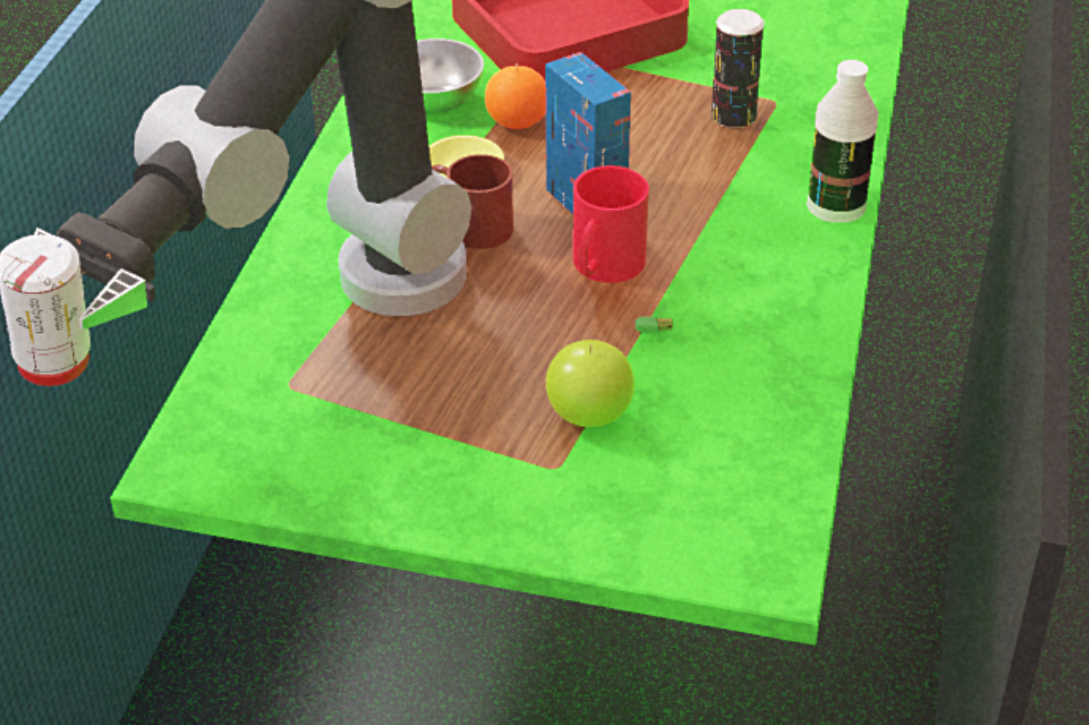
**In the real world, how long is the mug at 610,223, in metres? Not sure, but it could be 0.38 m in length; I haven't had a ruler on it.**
It's about 0.12 m long.

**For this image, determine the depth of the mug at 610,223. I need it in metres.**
Approximately 1.83 m.

